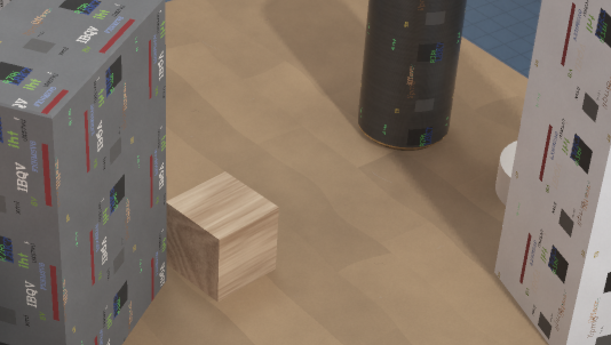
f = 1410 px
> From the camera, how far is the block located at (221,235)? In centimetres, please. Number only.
67
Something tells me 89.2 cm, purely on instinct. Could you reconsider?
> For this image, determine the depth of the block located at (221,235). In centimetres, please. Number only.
67
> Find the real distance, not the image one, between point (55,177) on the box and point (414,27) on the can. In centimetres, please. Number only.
27.2
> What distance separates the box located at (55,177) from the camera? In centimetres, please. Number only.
54.4
